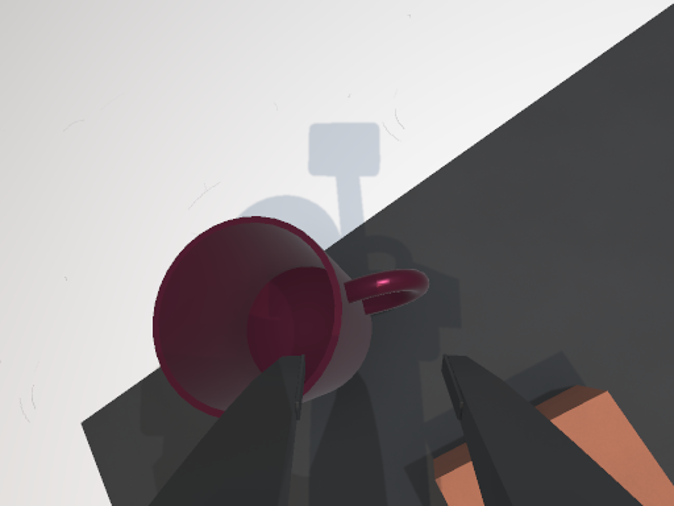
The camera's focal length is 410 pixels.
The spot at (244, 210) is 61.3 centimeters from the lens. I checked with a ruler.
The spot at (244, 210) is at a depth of 61.3 centimeters.
